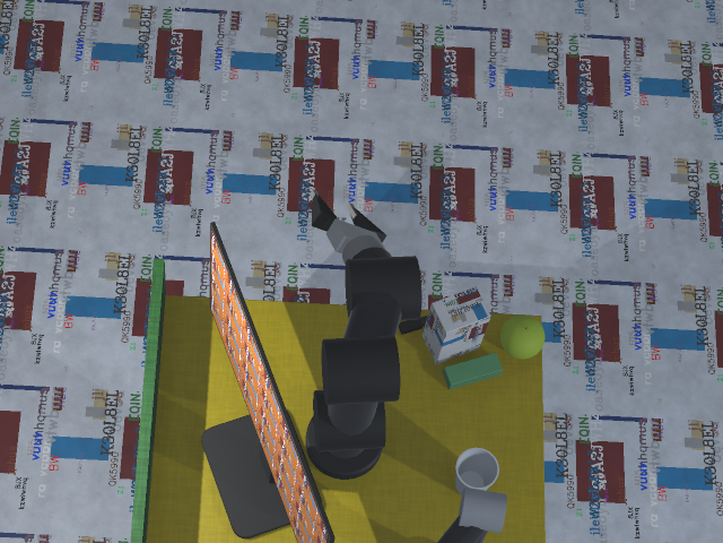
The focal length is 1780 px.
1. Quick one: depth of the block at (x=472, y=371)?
Roughly 3.33 m
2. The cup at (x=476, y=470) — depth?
Roughly 3.27 m
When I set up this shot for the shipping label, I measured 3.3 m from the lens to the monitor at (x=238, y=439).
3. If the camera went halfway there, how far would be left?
1.65 m
